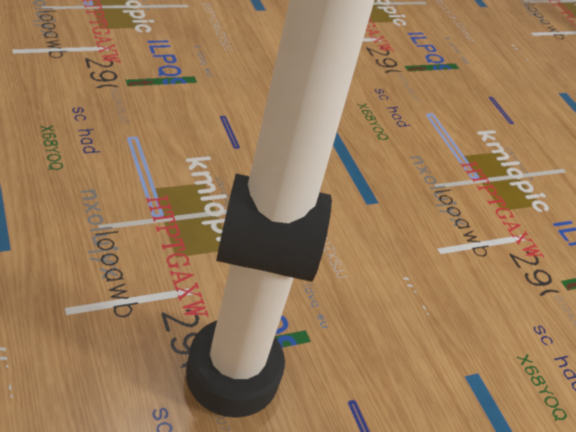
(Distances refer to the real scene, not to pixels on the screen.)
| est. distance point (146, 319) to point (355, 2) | 36.7 cm |
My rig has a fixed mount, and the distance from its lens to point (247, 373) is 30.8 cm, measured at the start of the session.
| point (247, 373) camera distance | 30.8 cm |
